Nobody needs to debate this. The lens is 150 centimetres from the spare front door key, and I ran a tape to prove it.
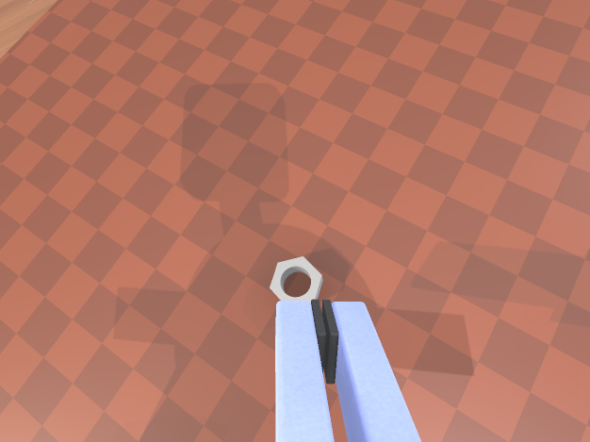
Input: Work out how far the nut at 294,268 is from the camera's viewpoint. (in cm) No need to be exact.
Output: 14 centimetres.
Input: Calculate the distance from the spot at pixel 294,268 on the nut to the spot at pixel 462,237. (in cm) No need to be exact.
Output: I'd say 6 centimetres.
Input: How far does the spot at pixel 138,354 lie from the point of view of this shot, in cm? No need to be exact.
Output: 14 centimetres.
